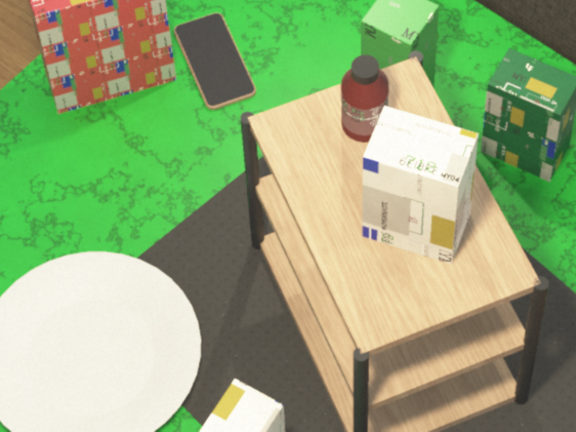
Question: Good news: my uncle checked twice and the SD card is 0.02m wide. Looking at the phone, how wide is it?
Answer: approximately 0.07m

